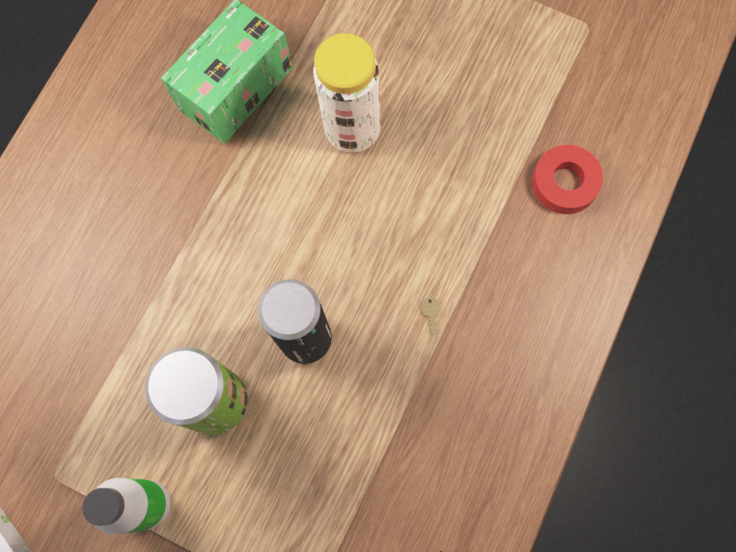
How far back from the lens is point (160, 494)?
73.5 centimeters
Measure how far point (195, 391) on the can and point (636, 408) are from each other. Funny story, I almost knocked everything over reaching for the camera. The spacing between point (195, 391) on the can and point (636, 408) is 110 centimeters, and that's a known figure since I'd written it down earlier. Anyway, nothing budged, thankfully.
110 centimeters
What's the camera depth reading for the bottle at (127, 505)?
70.1 centimeters
